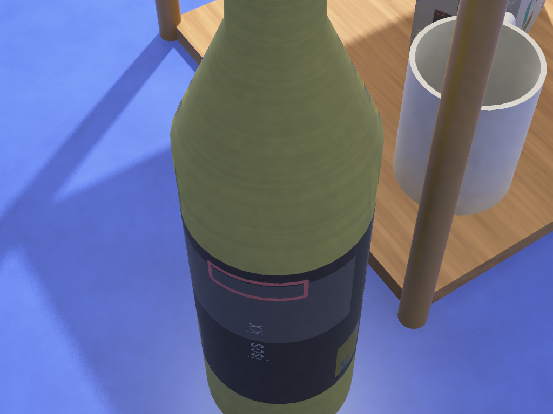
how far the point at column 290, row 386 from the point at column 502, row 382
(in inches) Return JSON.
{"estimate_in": 5}
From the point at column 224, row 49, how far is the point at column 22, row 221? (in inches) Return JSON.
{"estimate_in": 11.4}
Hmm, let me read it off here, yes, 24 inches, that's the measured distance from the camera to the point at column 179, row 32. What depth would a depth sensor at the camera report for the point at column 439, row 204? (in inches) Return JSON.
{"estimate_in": 15.5}
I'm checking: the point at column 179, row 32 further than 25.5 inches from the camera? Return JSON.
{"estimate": false}
